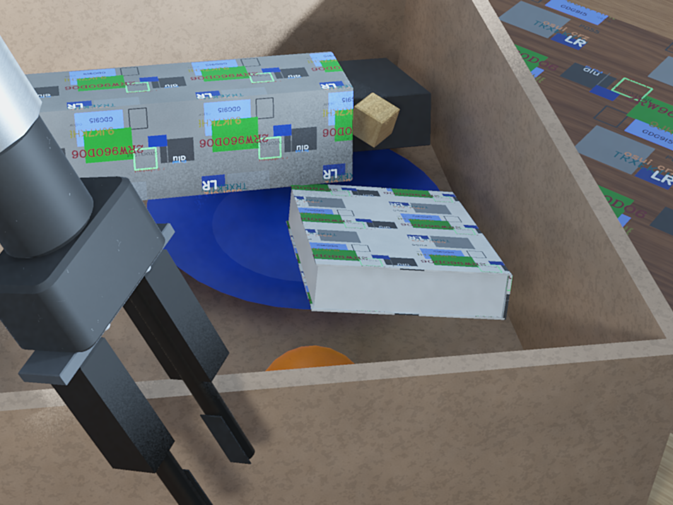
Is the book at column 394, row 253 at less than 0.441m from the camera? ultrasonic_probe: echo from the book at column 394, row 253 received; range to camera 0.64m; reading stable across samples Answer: no
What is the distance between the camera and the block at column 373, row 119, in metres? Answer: 0.817
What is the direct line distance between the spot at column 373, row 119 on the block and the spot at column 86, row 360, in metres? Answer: 0.417
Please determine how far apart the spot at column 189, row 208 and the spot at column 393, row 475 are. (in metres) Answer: 0.3
